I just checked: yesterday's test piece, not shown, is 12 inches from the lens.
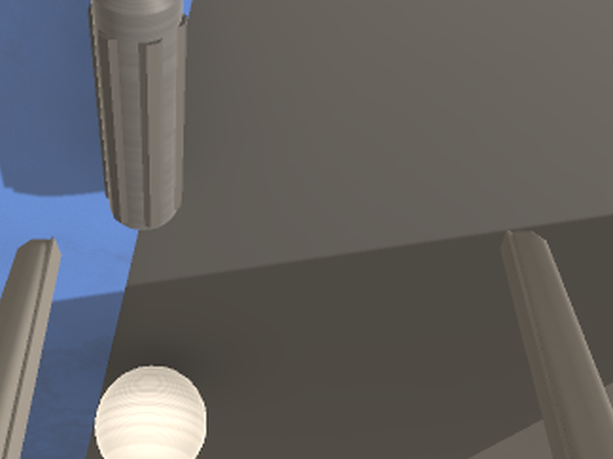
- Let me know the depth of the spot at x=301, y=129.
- 8 inches
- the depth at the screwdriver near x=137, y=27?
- 5.7 inches
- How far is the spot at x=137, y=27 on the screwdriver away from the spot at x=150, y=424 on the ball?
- 6.9 inches
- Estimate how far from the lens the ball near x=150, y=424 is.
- 11.1 inches
